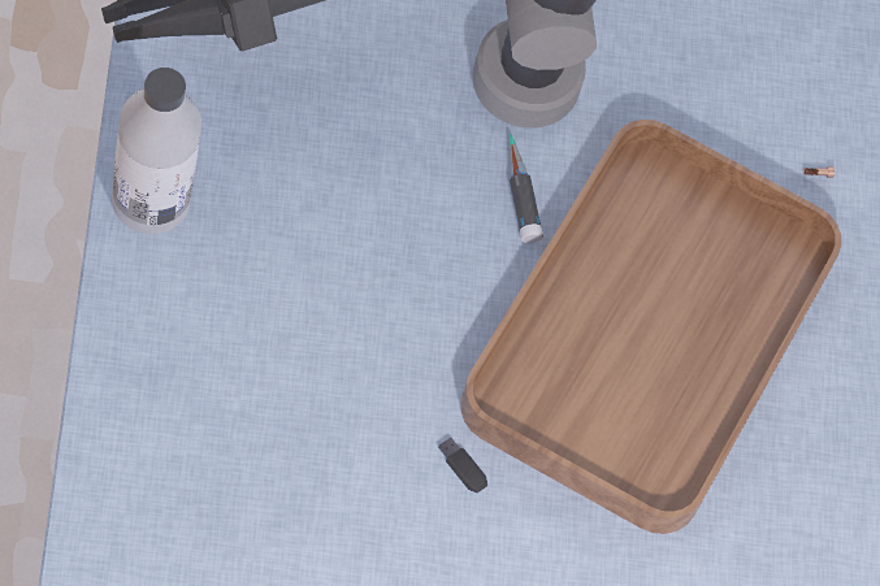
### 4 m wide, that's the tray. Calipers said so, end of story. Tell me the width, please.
I think there's been a mix-up: it looks like 0.2 m, not 4 m.

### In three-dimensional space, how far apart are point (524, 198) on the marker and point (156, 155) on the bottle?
Roughly 0.31 m.

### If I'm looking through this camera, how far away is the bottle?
Roughly 2.42 m.

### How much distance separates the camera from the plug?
Roughly 2.46 m.

